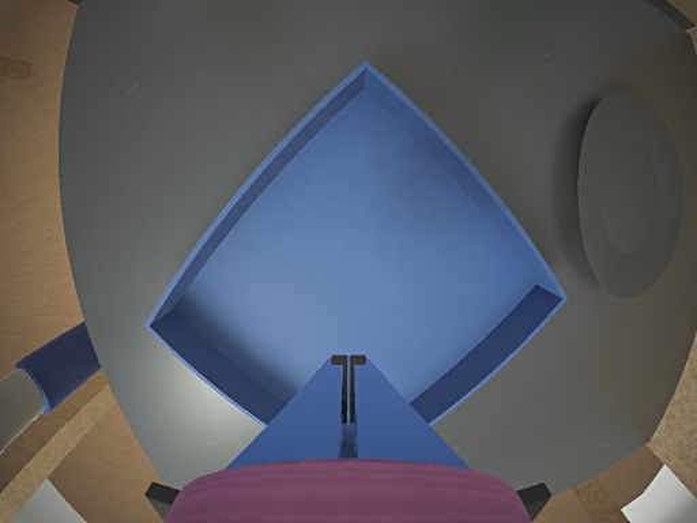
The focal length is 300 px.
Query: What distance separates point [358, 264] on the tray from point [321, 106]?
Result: 106 mm
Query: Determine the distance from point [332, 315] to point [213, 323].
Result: 95 mm
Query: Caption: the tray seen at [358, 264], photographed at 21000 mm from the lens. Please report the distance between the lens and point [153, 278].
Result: 209 mm
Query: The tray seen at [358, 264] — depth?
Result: I think there's been a mix-up: it looks like 204 mm, not 21000 mm.
